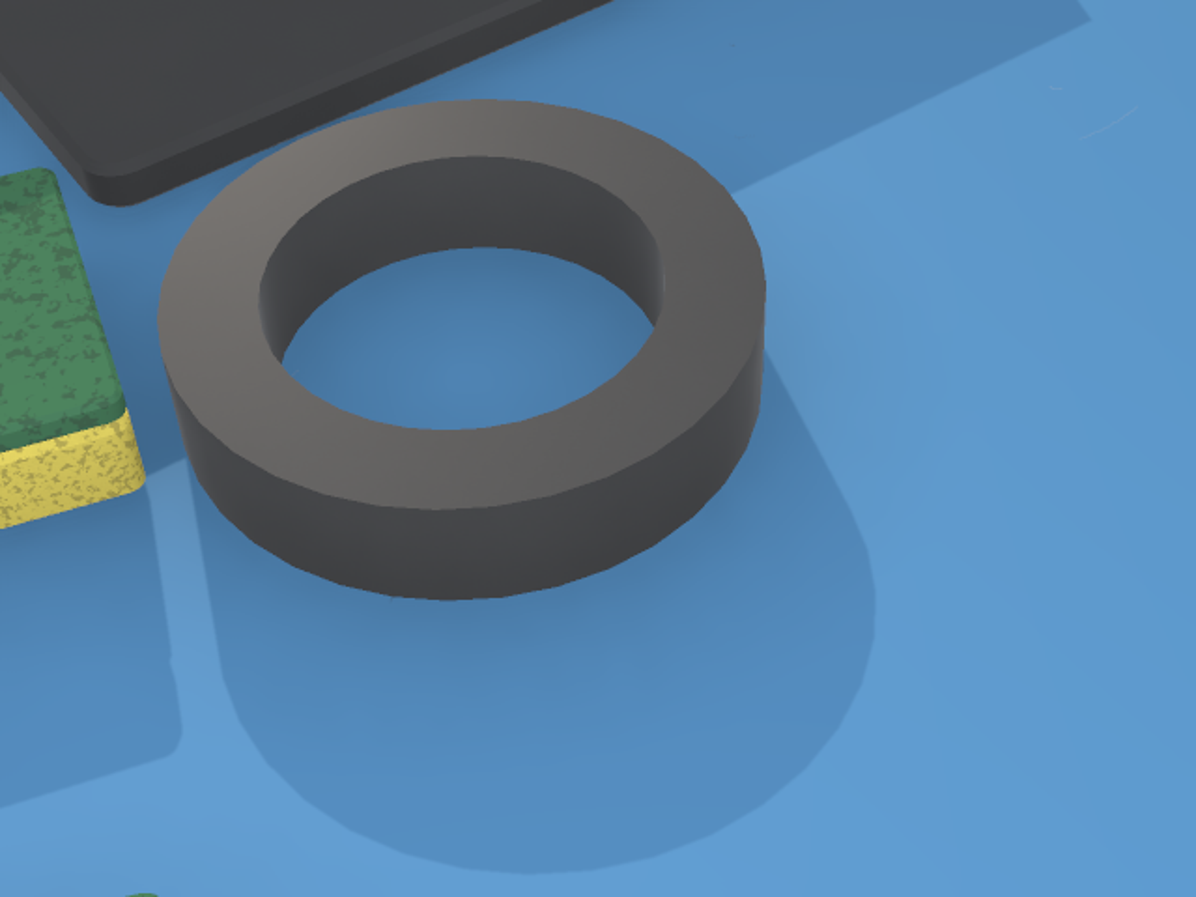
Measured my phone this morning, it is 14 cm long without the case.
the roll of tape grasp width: 10.8 cm
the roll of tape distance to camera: 35.7 cm
